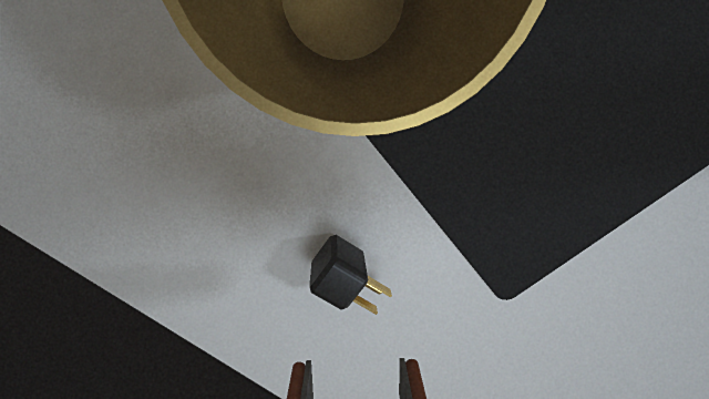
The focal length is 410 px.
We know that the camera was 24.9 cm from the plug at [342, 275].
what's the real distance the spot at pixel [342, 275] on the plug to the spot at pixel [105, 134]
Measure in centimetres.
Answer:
16.9 cm
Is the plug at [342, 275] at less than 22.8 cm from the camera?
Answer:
No
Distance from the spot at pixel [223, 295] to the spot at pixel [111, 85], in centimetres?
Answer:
15.3 cm
